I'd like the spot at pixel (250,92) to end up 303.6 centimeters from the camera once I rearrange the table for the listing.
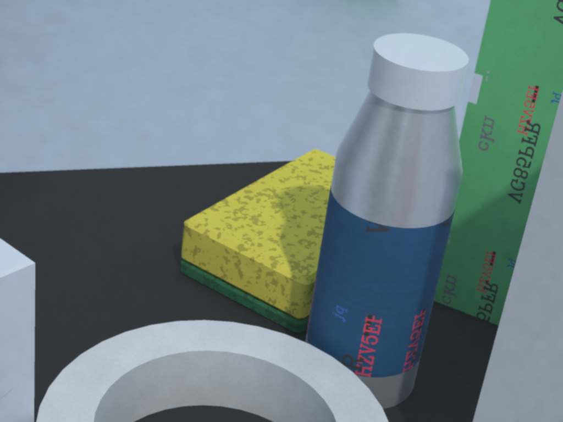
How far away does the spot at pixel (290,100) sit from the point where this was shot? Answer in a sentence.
The camera is separated from the spot at pixel (290,100) by 221.8 centimeters.

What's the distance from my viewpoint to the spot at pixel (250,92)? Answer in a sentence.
Along the camera's viewing axis, the spot at pixel (250,92) is 222.9 centimeters out.

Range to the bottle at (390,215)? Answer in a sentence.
The camera sees the bottle at (390,215) at a depth of 35.2 centimeters.

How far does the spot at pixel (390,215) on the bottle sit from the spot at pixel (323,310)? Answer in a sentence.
Going straight from the spot at pixel (390,215) on the bottle to the spot at pixel (323,310) covers 5 centimeters.

